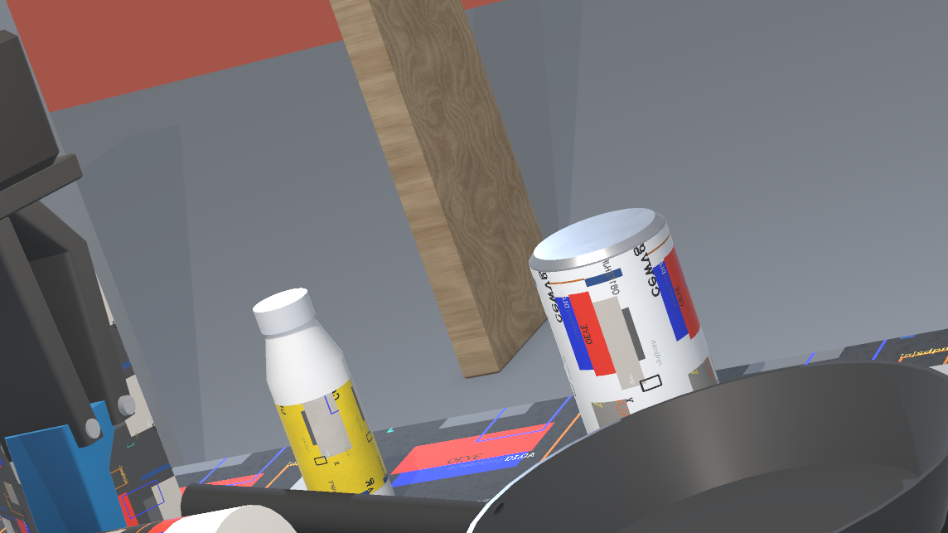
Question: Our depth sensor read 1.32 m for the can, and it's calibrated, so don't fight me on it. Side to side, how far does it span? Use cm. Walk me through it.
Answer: Distance ≈ 132.0 cm (given)
Endpoints: (554, 337), (688, 291)
Size in the image = sqrt((688 - 554)^2 + (337 - 291)^2) = 142 px
Focal length ≈ 2990 px
Actual size = distance * size in the image / focal length = 132.0 * 142 / 2990 = 6.3 cm
